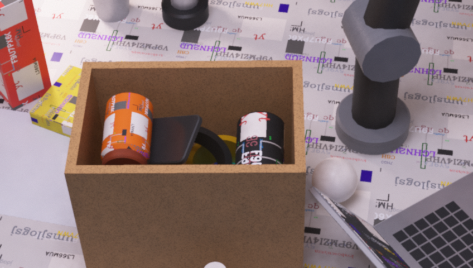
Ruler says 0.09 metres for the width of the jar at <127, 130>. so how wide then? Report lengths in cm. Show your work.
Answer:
Actual size = 9.0 cm (your figure)
No estimate is needed, so the answer is 9.0 cm.
